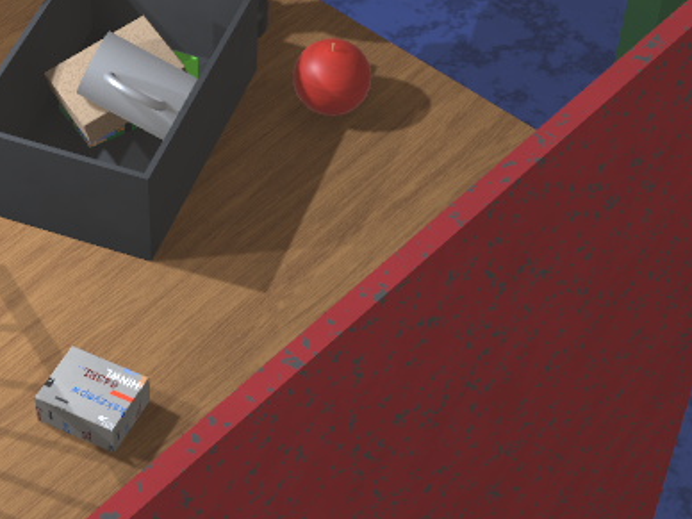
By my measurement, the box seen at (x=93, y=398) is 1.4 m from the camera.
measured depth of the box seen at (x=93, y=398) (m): 1.4
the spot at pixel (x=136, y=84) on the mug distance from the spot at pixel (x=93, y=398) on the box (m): 0.3
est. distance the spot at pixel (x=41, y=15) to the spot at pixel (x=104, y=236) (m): 0.2
